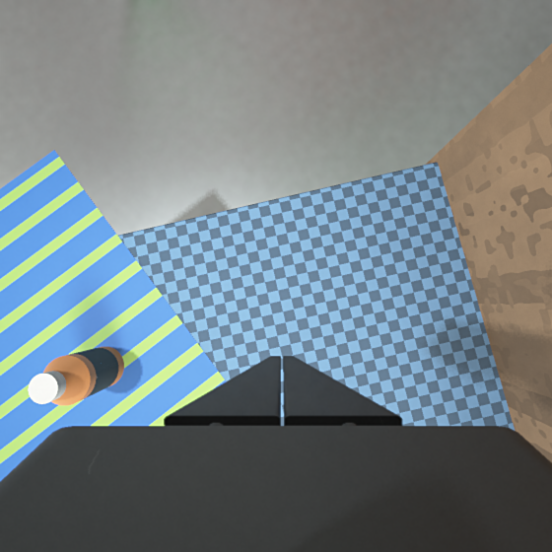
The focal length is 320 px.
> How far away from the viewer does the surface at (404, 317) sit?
About 17.2 in.
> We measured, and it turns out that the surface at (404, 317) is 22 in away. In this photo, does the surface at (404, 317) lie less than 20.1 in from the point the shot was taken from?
No.
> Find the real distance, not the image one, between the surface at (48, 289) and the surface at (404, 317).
About 24.9 in.
